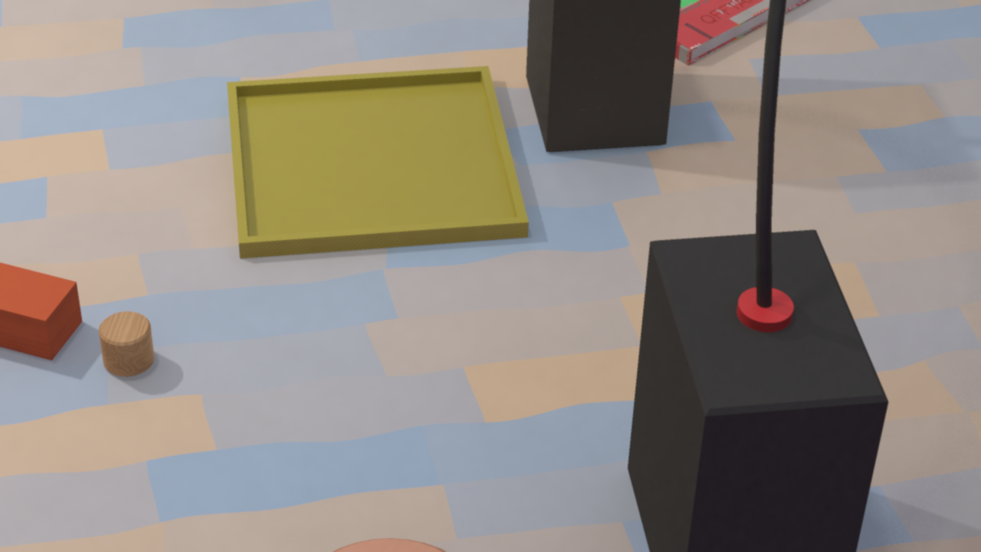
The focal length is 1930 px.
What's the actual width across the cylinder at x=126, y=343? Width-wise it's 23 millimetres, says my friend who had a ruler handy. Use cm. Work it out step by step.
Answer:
True span = 2.3 cm (your figure)
Answer: 2.3 cm
